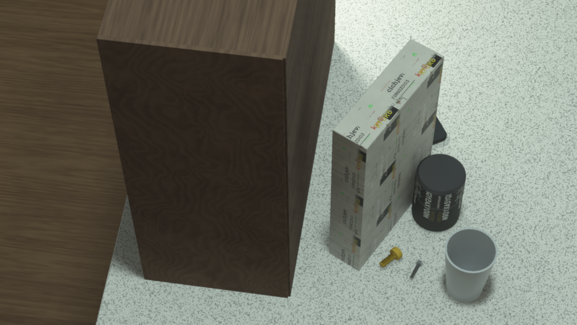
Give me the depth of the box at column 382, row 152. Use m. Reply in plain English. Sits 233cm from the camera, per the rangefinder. The camera is 2.33 m from the box at column 382, row 152.
